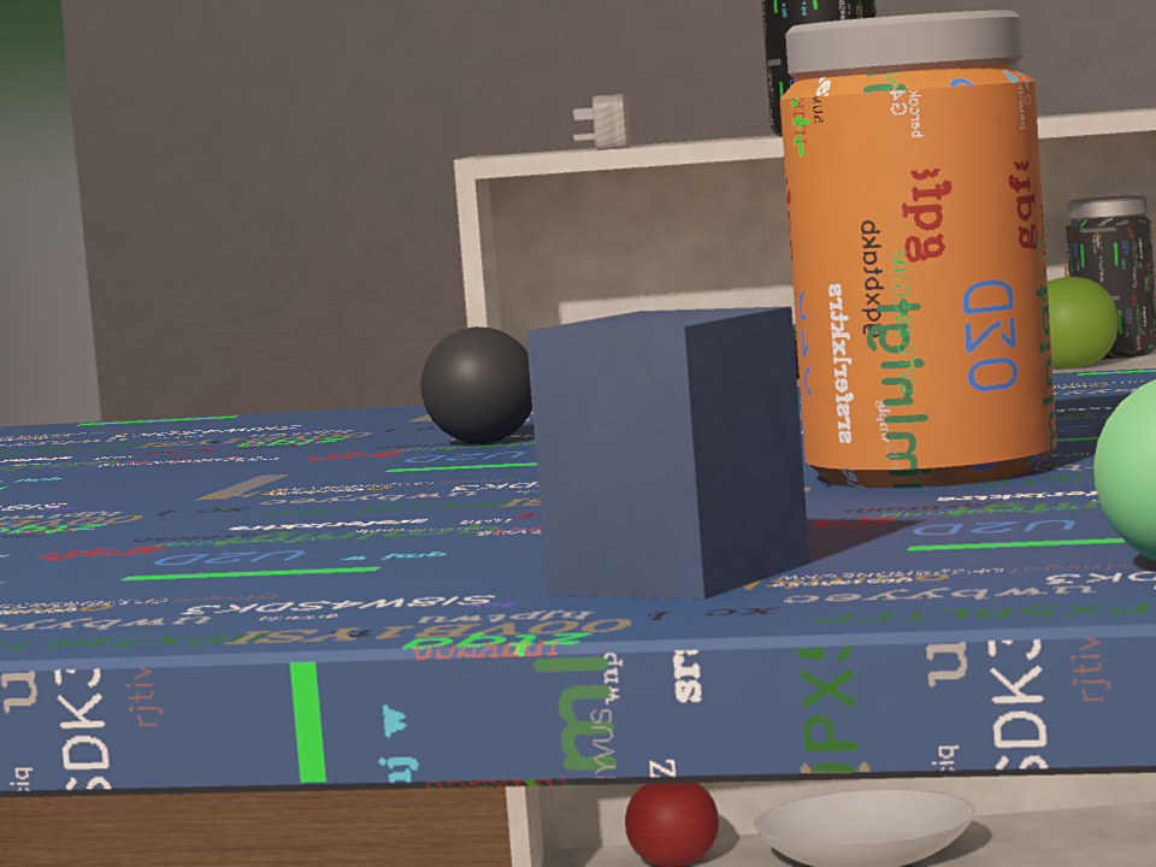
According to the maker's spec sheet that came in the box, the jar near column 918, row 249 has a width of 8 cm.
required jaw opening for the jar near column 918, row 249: 8 cm.
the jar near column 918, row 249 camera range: 89.4 cm.
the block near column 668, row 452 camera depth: 72.7 cm.
